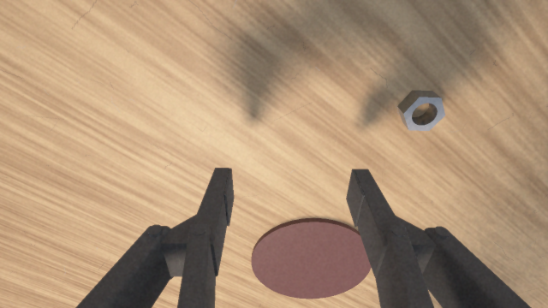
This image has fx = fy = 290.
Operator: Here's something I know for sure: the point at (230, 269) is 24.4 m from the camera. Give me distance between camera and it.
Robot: That 24.4 m doesn't fit this picture. I'd estimate 24.4 centimetres.
